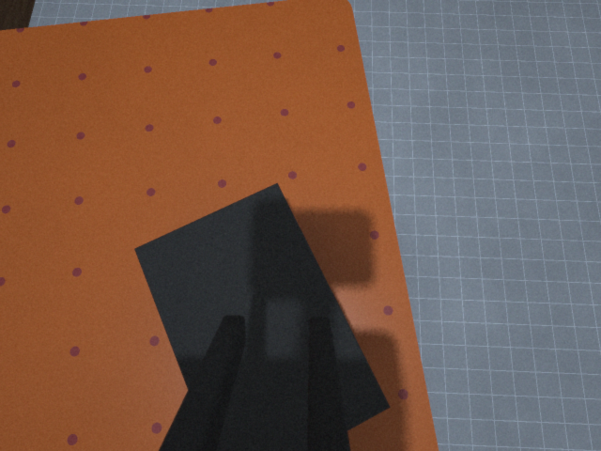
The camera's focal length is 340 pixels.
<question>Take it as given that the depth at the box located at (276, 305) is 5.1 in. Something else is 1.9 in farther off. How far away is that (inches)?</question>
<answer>7 in</answer>
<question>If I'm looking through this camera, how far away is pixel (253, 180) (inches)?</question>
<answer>7.6 in</answer>
